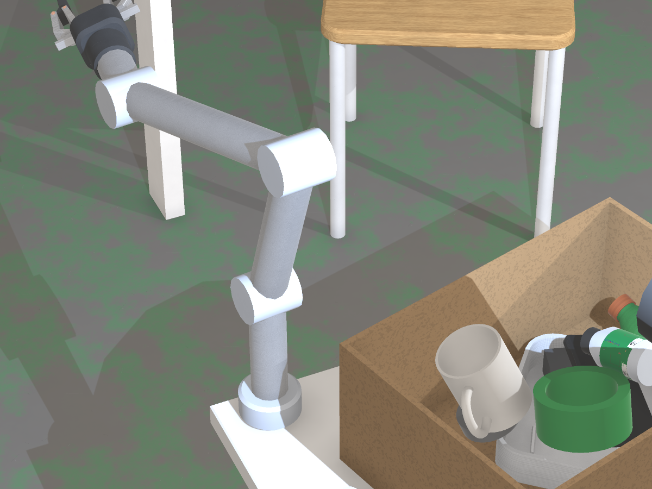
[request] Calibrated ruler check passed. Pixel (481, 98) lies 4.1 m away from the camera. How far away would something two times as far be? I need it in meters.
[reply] 8.2 m
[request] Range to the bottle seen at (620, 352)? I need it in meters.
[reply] 2.09 m
